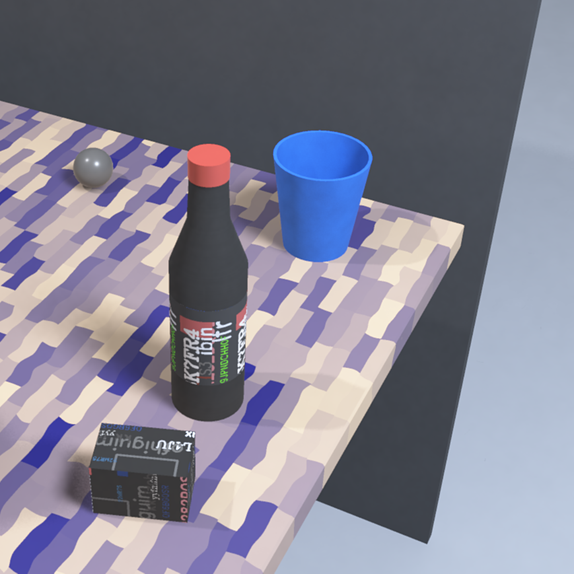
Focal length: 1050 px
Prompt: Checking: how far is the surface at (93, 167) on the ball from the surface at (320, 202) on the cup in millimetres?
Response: 262

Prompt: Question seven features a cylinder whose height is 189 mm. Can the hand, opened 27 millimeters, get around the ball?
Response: no

